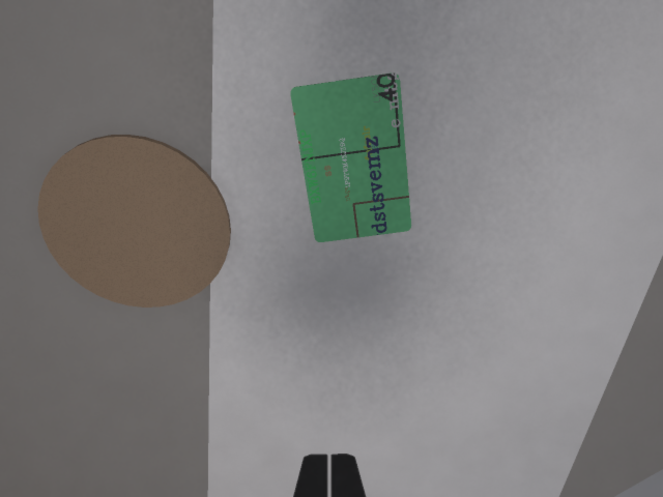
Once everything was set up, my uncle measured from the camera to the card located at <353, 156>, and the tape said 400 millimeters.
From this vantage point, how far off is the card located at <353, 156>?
400 millimeters
